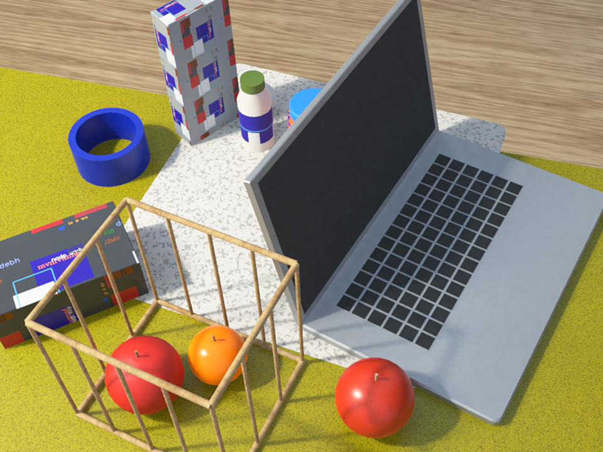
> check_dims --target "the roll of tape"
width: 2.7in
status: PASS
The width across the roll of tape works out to 2.7in.
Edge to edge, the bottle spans 1.2in.
